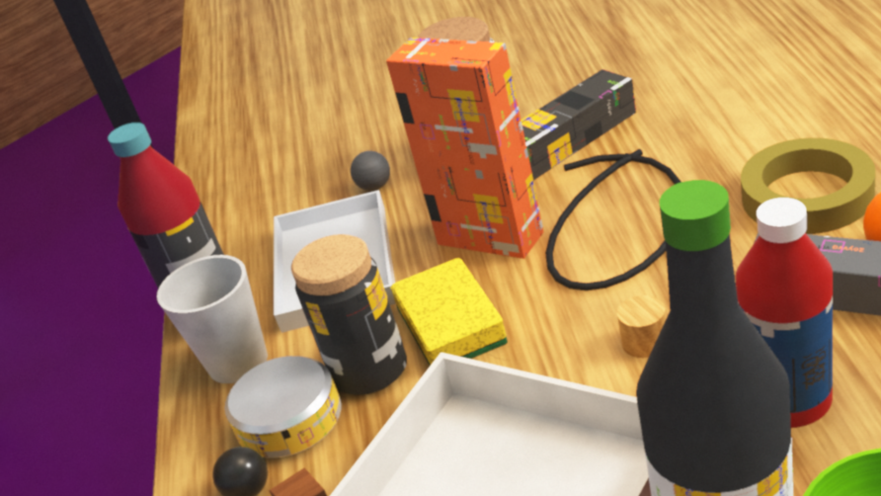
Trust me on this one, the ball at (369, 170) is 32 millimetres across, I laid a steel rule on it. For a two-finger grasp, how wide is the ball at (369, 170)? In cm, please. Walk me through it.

Real size ~ 3.2 cm (from the question)
Answer: 3.2 cm
